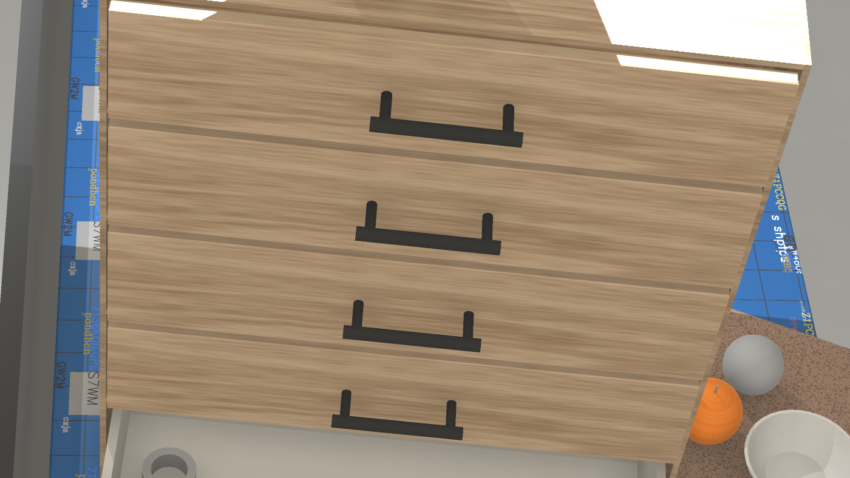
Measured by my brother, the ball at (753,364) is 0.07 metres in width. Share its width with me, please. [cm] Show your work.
Physical size ≈ 7.0 cm (as stated)
Answer: 7.0 cm
